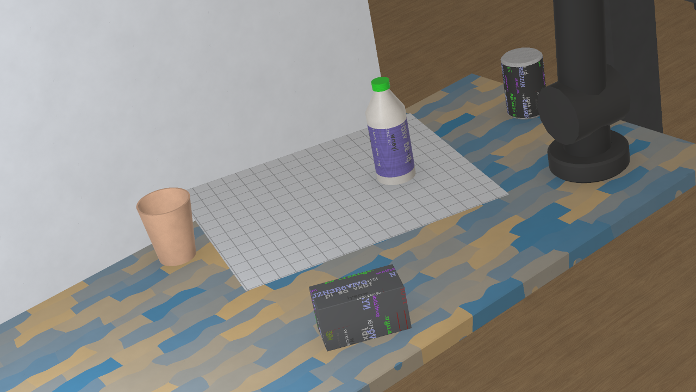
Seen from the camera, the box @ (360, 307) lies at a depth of 1.95 meters.
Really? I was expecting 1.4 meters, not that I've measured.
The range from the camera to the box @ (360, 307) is 1.95 meters.
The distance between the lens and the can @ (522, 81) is 2.45 meters.
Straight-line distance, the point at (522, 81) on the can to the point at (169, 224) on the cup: 0.68 meters.
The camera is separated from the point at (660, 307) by 3.19 meters.
